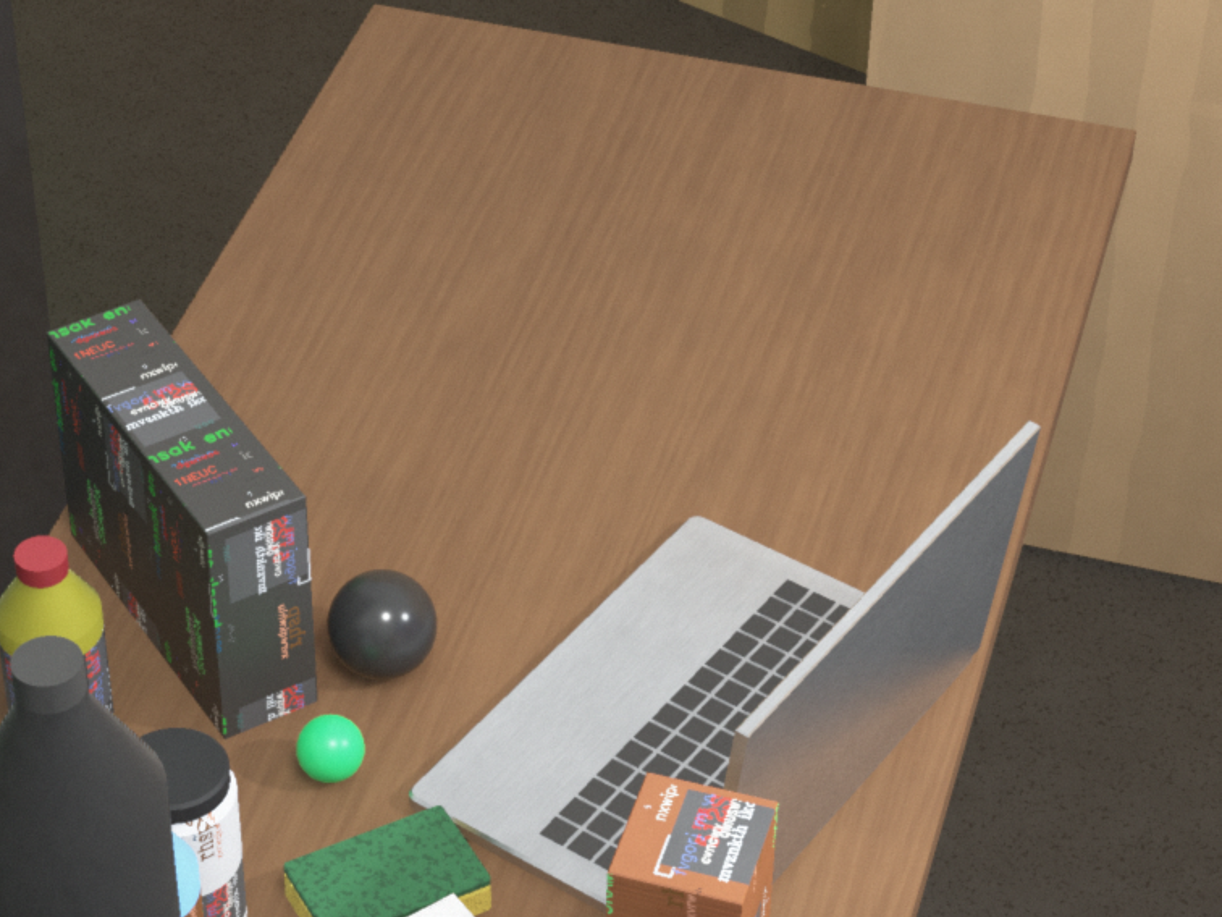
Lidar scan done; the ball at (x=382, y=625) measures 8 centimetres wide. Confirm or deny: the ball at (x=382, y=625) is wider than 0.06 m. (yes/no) Yes
